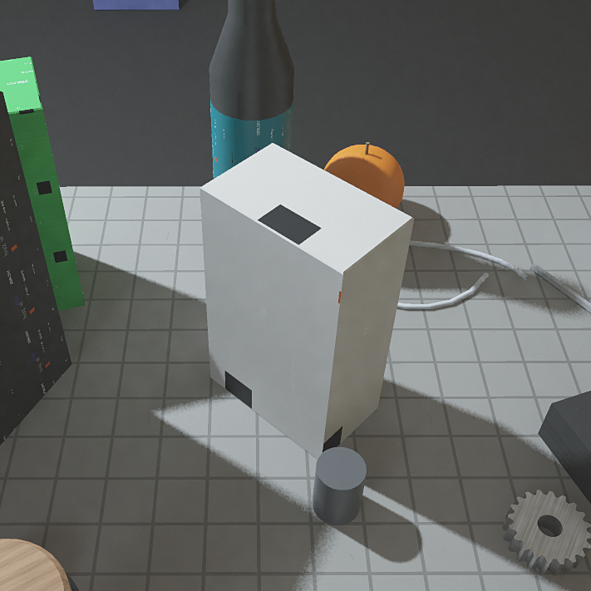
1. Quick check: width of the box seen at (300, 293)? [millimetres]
112 mm
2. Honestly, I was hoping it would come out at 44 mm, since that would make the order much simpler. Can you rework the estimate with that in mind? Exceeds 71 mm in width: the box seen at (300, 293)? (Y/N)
Y
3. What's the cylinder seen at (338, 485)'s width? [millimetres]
27 mm
